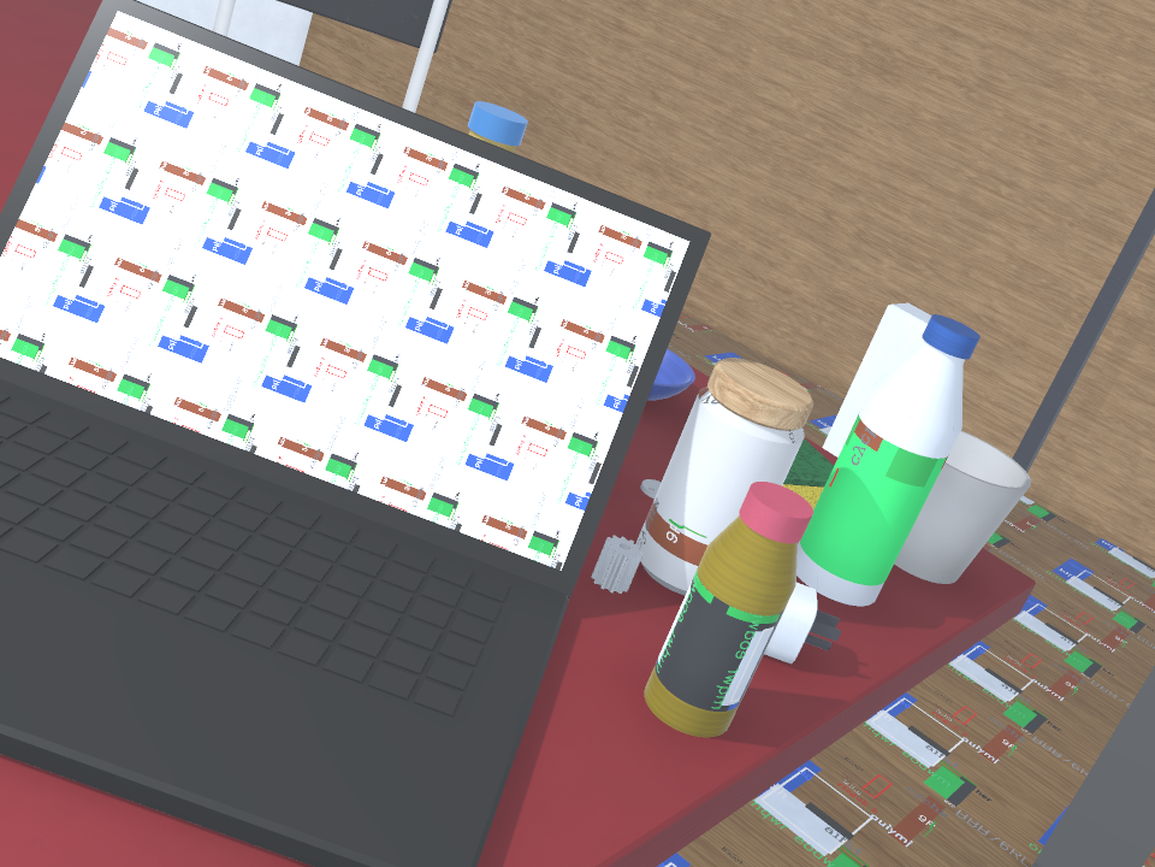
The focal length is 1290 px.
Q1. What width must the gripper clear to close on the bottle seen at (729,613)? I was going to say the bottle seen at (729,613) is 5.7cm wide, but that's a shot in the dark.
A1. Roughly 4.2cm.

